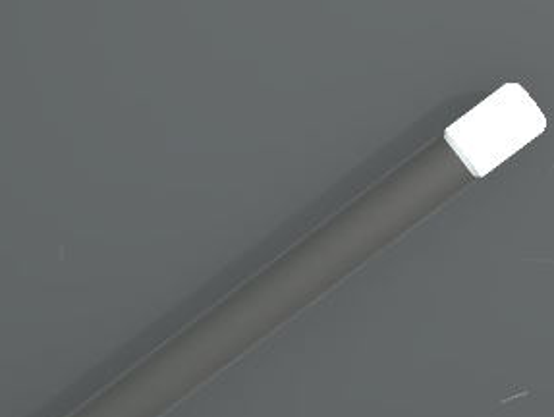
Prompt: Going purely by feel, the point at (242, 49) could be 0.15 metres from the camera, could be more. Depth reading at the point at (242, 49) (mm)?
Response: The point at (242, 49) has a depth from the camera of 128mm.

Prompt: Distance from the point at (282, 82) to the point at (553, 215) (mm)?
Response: Between the point at (553, 215) and the point at (282, 82), the distance is 50mm.

